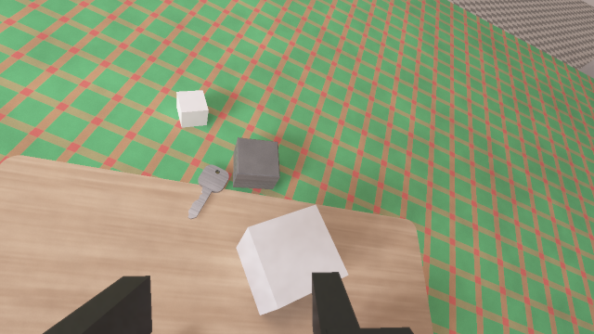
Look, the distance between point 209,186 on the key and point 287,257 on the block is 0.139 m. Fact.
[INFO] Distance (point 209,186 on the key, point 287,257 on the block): 0.139 m
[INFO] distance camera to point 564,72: 0.835 m
